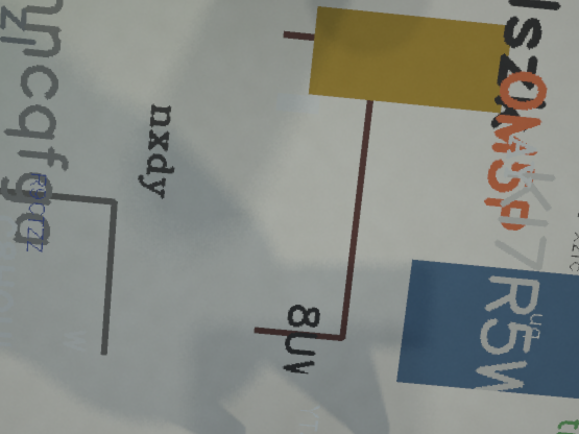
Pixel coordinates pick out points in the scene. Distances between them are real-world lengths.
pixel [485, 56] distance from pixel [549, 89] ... 0.8 in
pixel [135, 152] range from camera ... 5.7 in
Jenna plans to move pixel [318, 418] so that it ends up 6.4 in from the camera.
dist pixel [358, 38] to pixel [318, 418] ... 4.2 in
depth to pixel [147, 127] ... 5.7 in
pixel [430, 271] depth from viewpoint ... 6.1 in
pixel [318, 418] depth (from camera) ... 6.2 in
